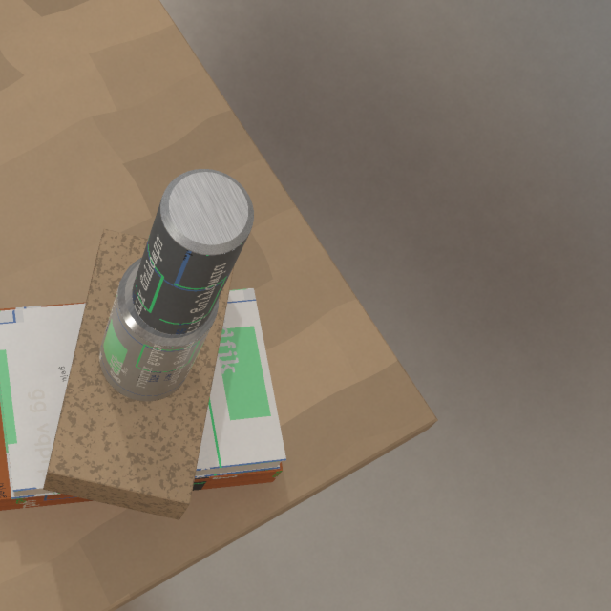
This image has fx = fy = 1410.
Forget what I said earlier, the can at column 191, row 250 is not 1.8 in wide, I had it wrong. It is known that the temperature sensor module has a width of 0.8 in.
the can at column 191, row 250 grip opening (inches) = 2
